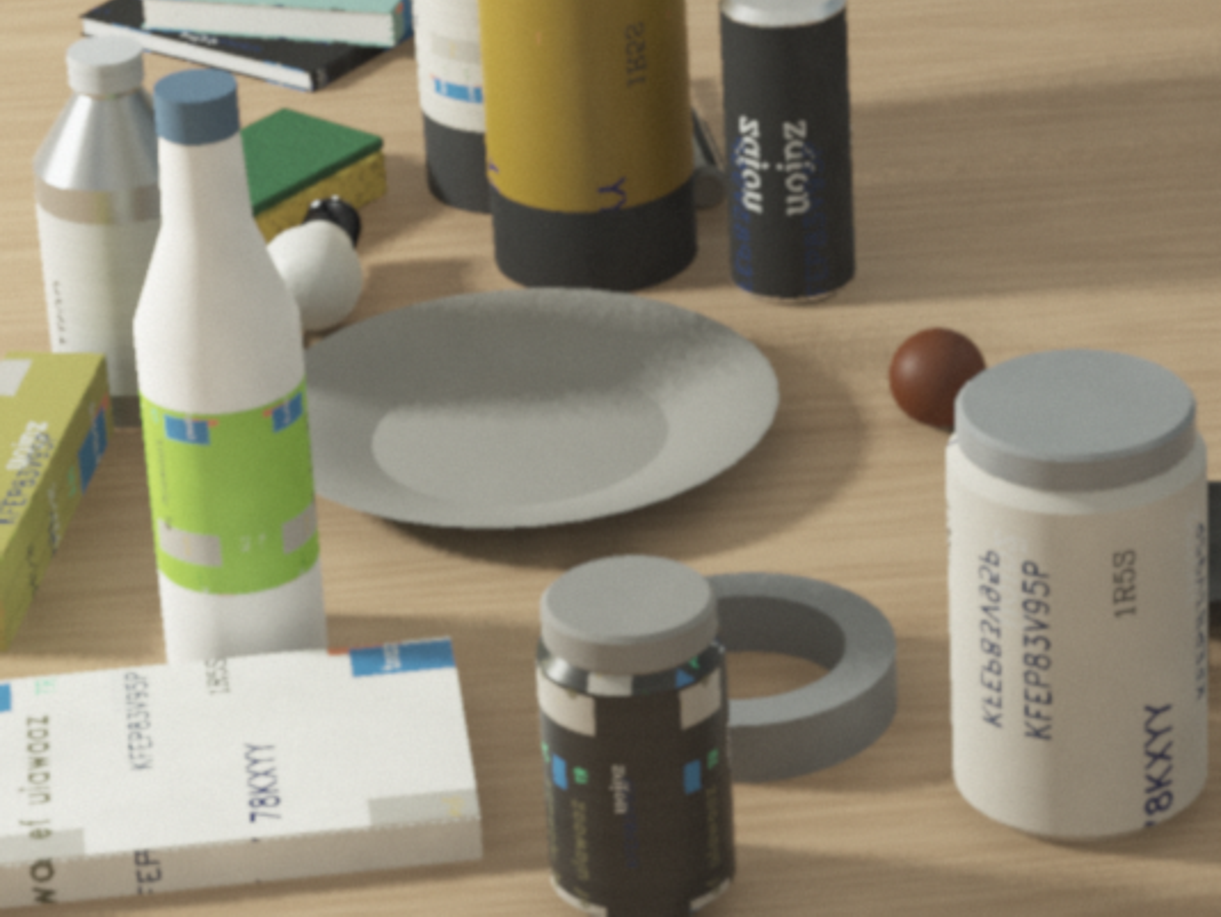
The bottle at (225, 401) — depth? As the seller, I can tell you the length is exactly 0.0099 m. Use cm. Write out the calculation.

0.0099 m can't be right, so I'll go by the picture.
Actual size ≈ 22.2 cm
Edge pixels: (193, 69), (248, 654)
Apparent size = √((248 - 193)² + (654 - 69)²) = 588 px
Focal length ≈ 5330 px
Depth = focal length · actual size / apparent size = 5330 · 22.2 / 588 = 201.2 cm
